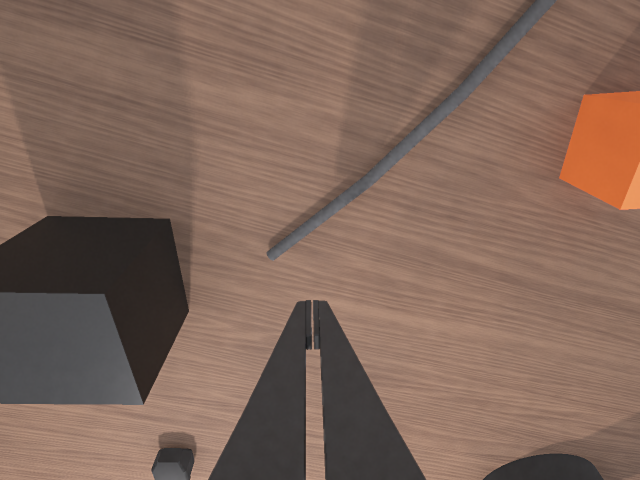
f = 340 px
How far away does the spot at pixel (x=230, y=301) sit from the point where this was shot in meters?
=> 0.168m.
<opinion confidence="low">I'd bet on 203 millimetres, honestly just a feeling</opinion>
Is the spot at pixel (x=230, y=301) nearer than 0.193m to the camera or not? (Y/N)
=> Y.
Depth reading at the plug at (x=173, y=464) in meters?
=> 0.216m.
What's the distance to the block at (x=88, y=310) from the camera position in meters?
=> 0.103m.
